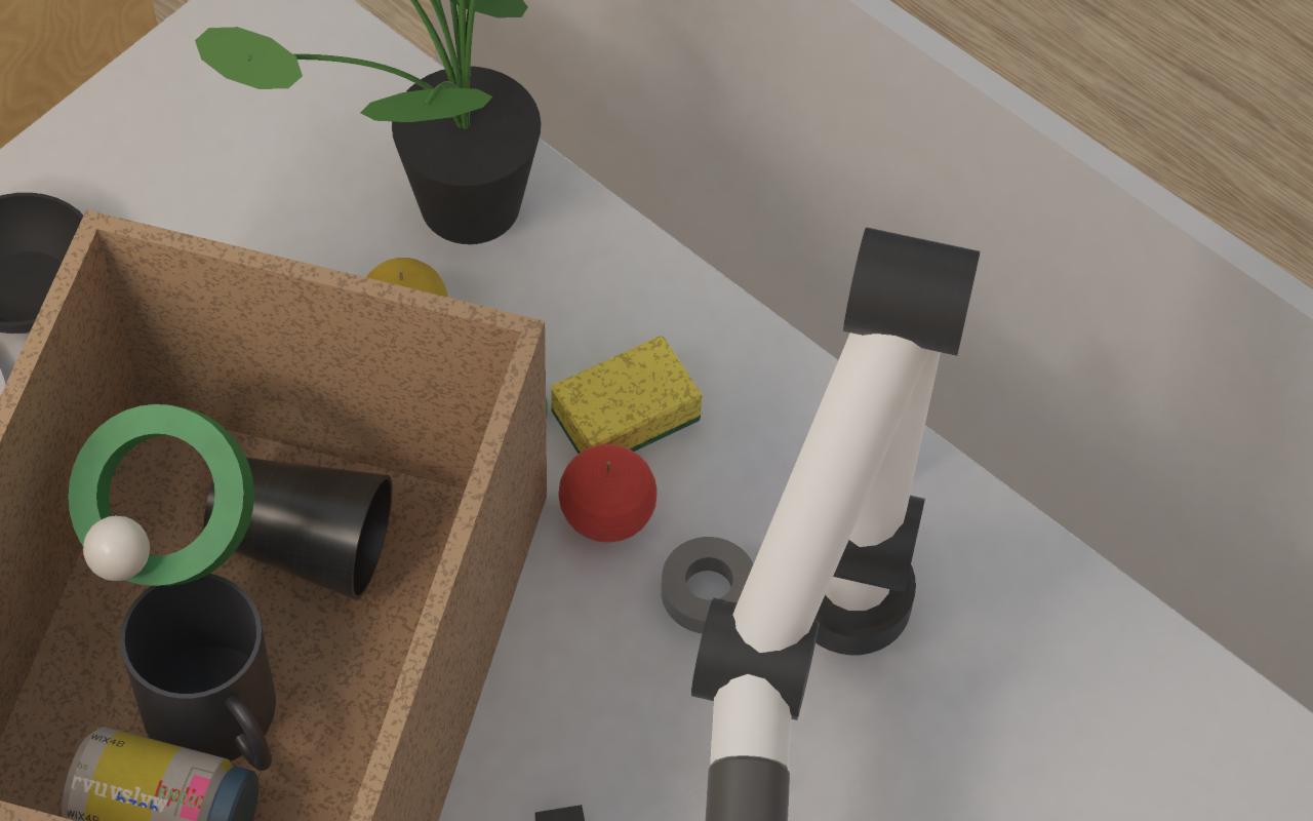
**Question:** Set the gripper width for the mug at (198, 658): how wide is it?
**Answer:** 0.3 ft

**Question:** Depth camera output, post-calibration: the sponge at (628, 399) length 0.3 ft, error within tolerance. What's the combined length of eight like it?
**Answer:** 2.4 ft

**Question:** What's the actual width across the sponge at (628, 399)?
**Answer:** 0.2 ft

